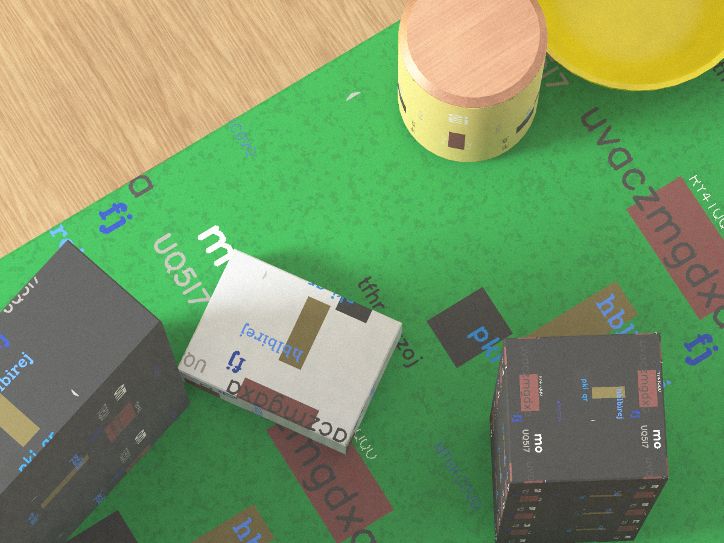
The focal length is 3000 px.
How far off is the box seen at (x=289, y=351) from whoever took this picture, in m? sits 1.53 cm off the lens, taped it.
It looks closer to 1.53 meters, so I'd double-check that 1.53 cm.
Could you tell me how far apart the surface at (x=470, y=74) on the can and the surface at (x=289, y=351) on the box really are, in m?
0.17 meters.
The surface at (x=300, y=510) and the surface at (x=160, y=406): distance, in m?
0.1 meters.
